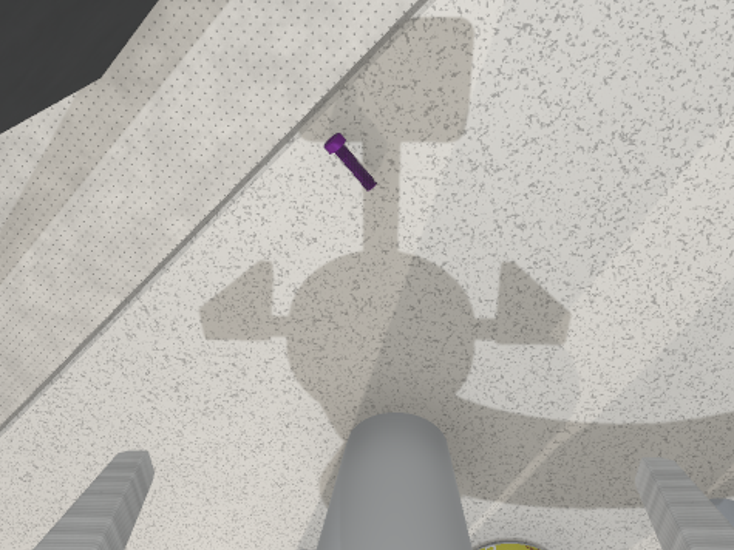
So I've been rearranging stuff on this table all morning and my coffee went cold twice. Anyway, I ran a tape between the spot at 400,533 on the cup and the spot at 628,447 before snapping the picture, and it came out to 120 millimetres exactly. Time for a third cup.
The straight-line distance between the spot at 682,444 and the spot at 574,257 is 111 millimetres.
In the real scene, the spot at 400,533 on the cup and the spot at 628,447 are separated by 120 millimetres, point to point.
